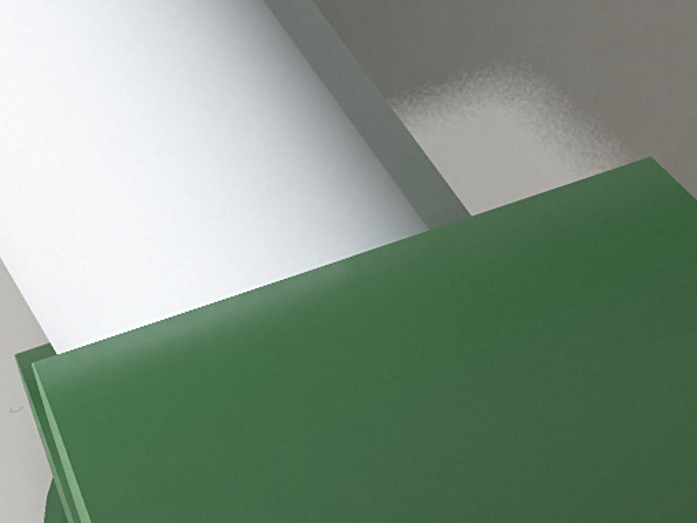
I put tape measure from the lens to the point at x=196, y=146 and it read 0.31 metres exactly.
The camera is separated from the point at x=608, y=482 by 0.27 metres.
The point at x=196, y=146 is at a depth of 0.31 metres.
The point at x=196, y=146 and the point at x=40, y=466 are 0.21 metres apart.
